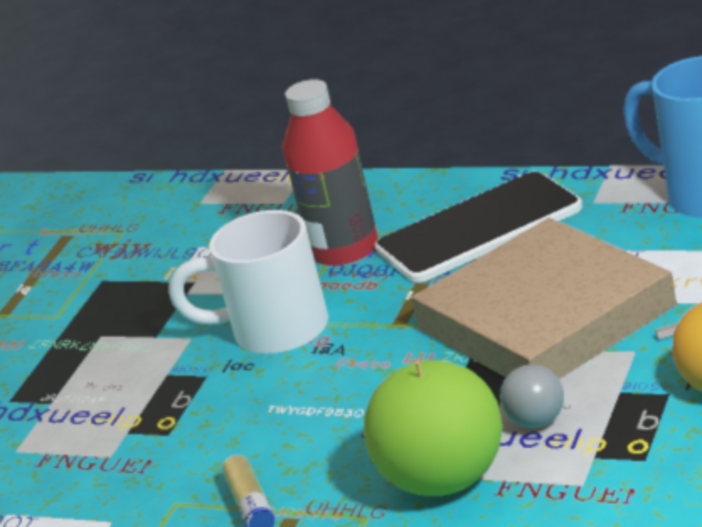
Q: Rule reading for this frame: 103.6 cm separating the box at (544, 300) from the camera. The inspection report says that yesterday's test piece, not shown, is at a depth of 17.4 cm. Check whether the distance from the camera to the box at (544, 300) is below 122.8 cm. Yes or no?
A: Yes
